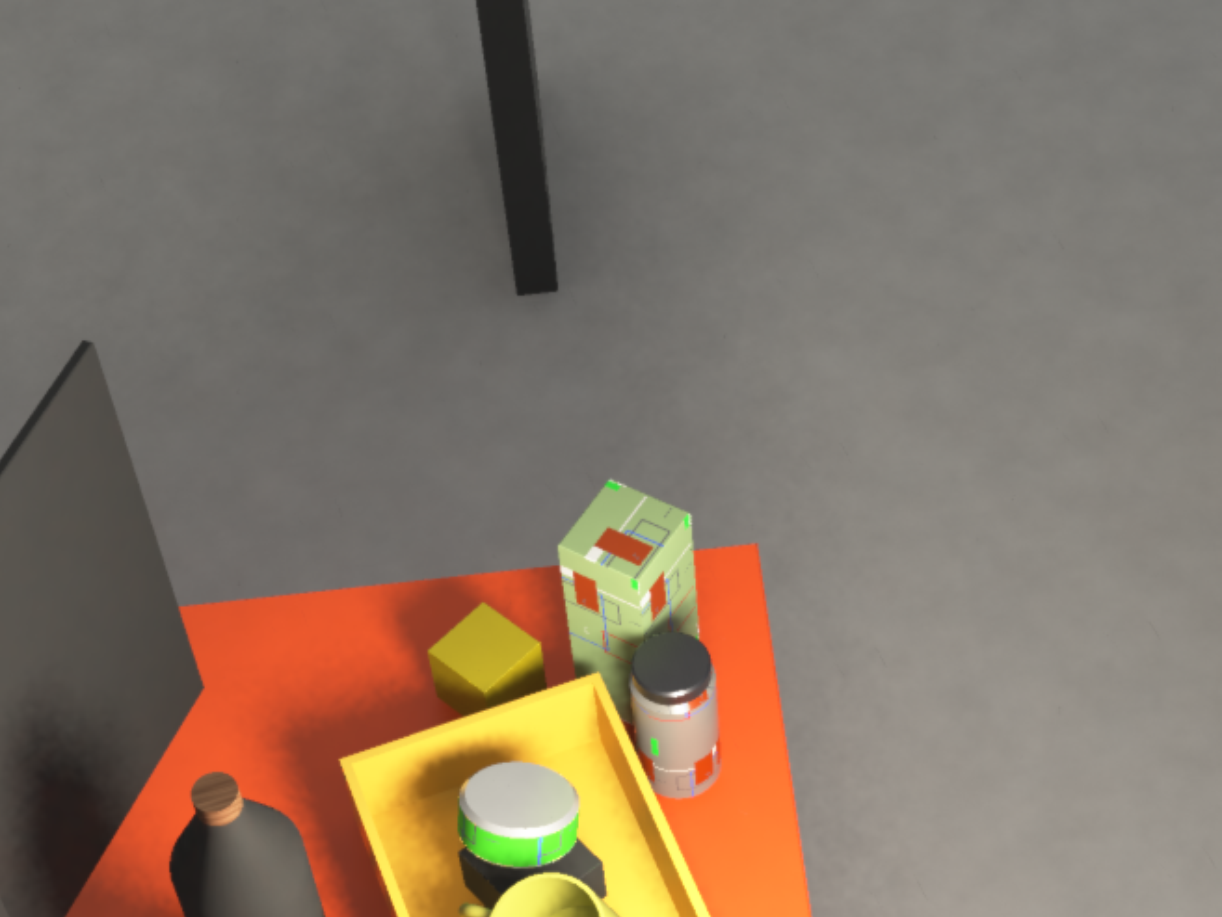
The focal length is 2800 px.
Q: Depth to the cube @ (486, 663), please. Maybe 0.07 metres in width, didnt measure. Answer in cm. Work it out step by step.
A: Physical span: about 8.1 cm
Endpoints: (431, 674), (534, 640)
Span in the image = sqrt((534 - 431)^2 + (674 - 640)^2) = 108 px
Distance = focal length * physical span / span in the image = 2800 * 8.1 / 108 = 210.0 cm
